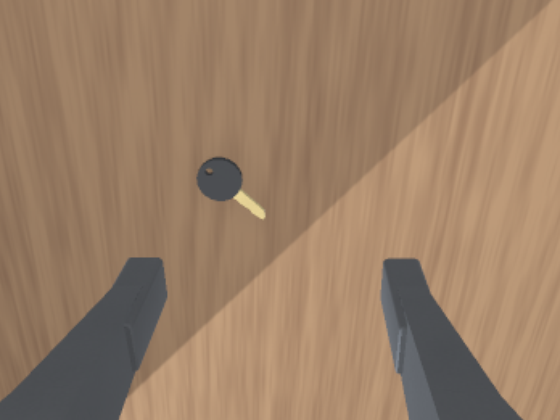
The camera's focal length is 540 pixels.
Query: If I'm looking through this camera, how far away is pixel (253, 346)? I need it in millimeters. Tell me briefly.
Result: It's roughly 332mm from the lens.
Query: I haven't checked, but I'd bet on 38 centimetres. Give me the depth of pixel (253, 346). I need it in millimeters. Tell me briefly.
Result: Looks like 332mm.
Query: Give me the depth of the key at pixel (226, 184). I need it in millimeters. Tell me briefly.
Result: Estimated at 278mm.
